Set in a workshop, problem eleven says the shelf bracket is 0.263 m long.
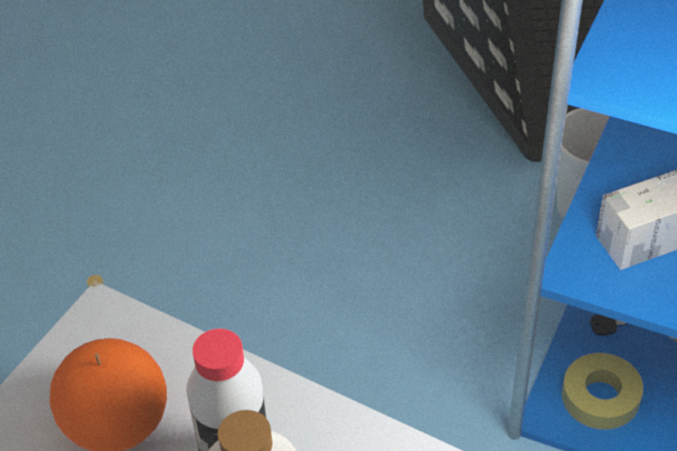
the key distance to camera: 1.193 m
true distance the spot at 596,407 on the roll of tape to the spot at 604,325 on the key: 0.104 m
